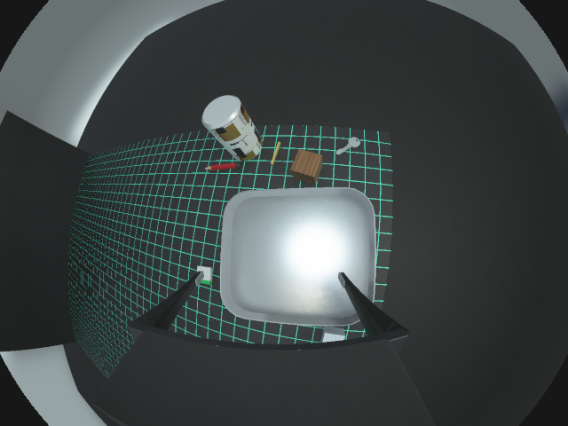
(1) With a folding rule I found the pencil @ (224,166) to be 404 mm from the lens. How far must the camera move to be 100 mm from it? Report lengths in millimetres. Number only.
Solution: 304
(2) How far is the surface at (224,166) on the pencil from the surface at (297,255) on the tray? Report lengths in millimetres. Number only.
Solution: 240
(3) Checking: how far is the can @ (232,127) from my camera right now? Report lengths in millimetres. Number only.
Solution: 292
